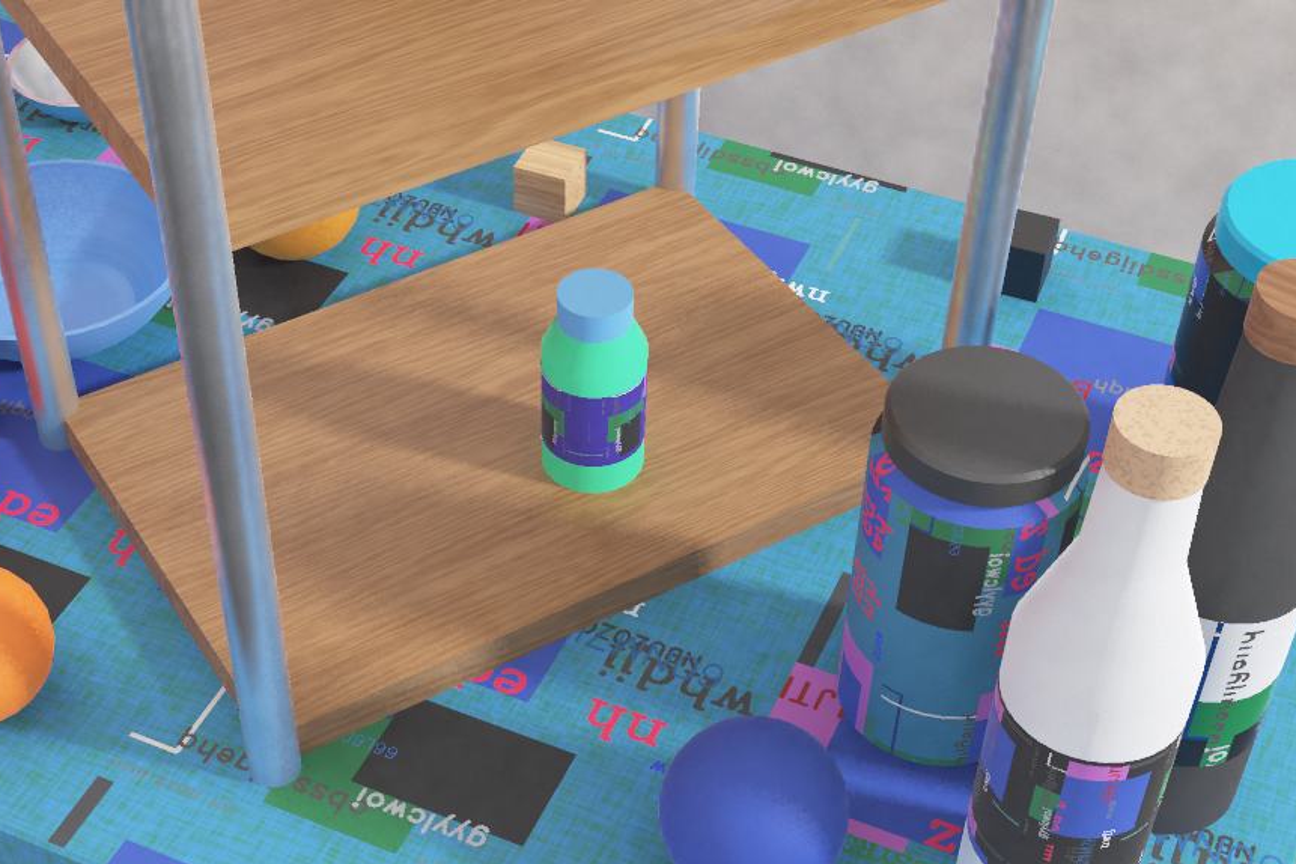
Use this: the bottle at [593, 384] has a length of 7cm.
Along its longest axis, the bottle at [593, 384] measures 7cm.
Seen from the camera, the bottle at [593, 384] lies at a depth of 63cm.
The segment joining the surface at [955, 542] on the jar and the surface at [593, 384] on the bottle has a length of 14cm.
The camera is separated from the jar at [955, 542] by 54cm.
